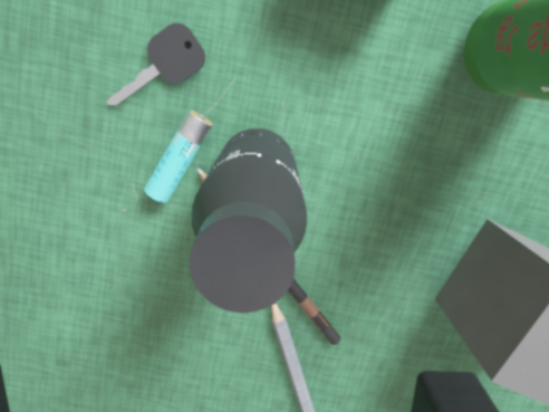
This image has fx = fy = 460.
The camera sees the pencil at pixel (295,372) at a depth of 11.3 in.
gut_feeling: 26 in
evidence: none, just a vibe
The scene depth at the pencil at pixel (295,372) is 11.3 in.
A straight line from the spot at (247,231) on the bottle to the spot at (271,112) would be 5.3 in long.
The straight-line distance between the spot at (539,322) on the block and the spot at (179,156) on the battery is 7.3 in.
